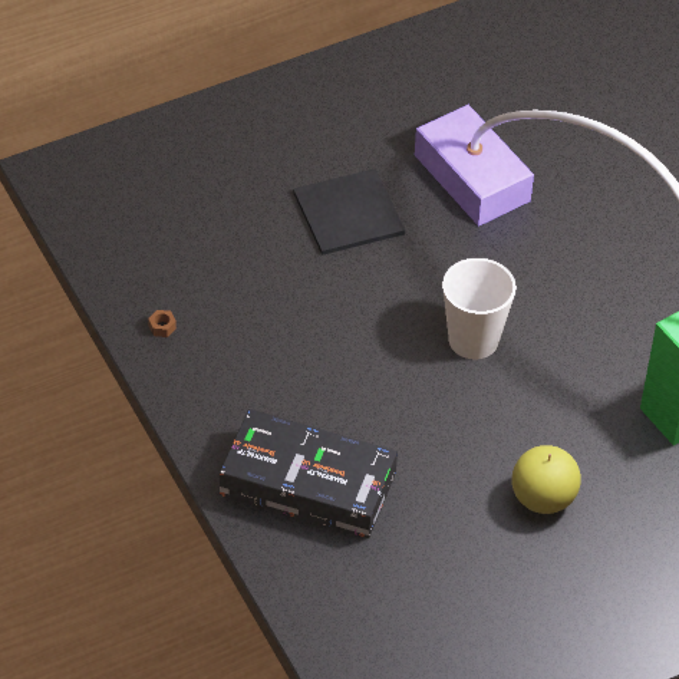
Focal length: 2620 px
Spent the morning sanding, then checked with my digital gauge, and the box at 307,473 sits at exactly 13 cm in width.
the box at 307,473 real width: 13 cm.
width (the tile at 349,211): 14 cm.
